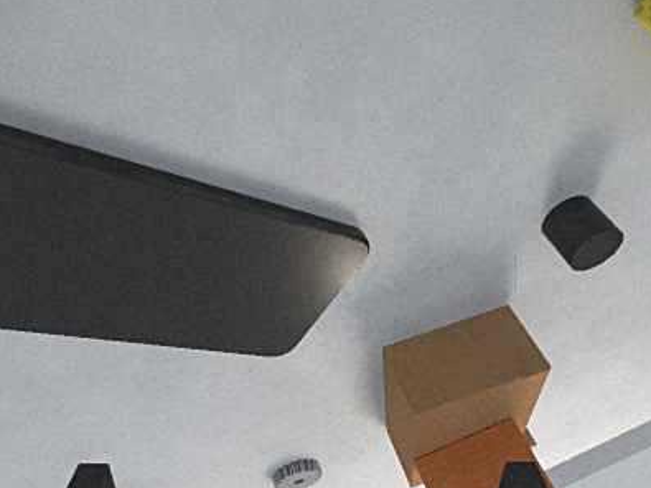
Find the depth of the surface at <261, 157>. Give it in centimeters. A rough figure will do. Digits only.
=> 18
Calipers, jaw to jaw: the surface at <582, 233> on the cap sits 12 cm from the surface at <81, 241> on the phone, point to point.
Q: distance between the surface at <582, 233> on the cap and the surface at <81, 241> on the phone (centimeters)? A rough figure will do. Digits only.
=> 12
